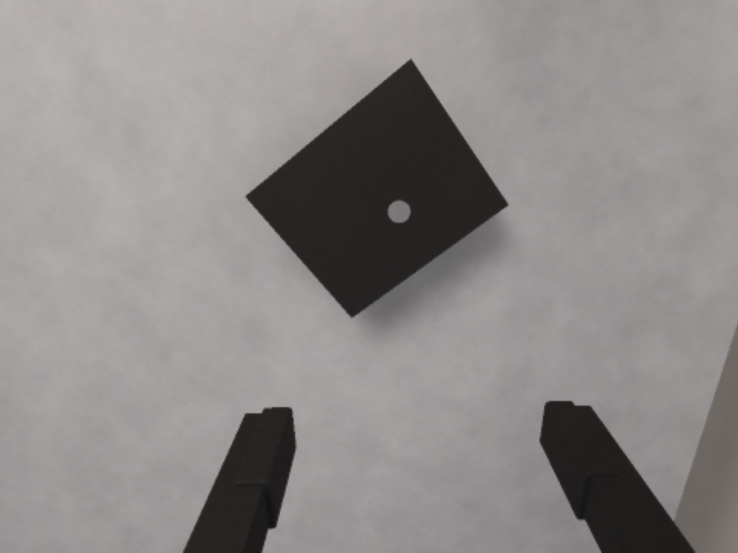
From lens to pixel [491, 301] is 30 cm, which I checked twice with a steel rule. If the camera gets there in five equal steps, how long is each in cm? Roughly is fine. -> 6 cm
